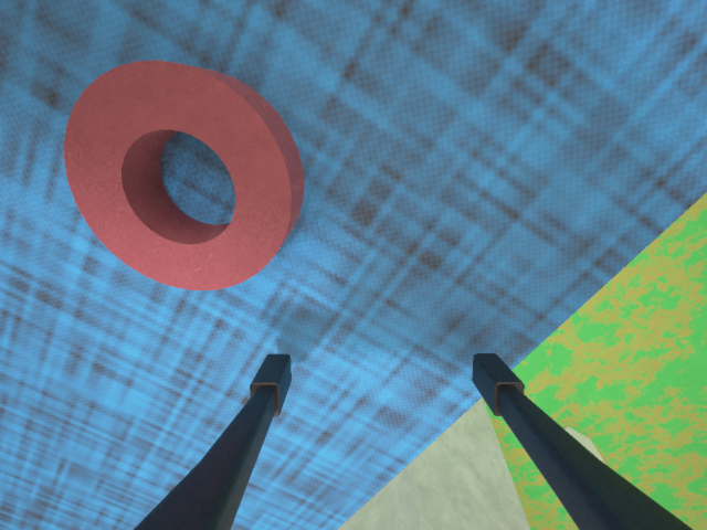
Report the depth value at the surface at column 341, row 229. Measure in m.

The depth is 0.12 m.

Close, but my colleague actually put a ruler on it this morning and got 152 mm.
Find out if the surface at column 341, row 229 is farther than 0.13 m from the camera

yes

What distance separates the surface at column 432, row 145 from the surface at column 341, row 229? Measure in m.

Straight line: 0.05 m.

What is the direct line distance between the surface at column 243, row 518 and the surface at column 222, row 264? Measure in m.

Straight line: 0.208 m.

